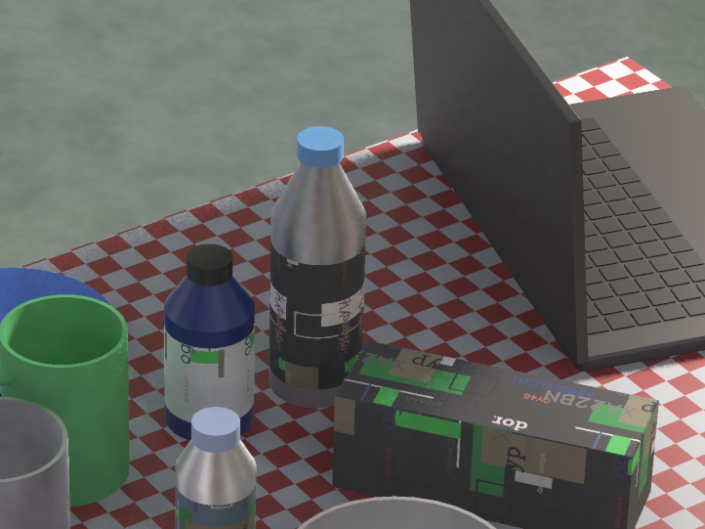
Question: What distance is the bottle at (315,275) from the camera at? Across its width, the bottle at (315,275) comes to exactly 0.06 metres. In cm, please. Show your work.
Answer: Real size ≈ 6.0 cm (from the question)
Edges: (271, 266), (365, 267)
Apparent size = √((365 − 271)² + (267 − 266)²) = 94 px
Focal length ≈ 3620 px
Depth = focal length × real size ÷ apparent size = 3620 × 6.0 ÷ 94 = 231.1 cm
